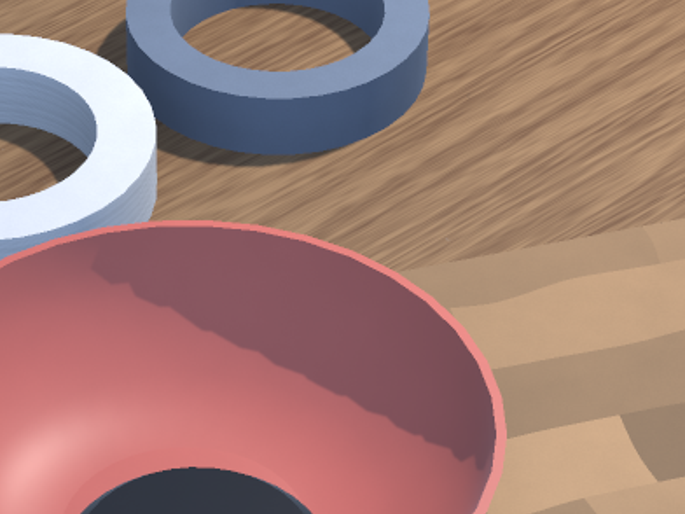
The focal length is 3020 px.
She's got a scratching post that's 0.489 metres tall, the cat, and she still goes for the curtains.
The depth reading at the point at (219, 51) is 1.096 metres.
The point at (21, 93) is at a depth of 1.05 metres.
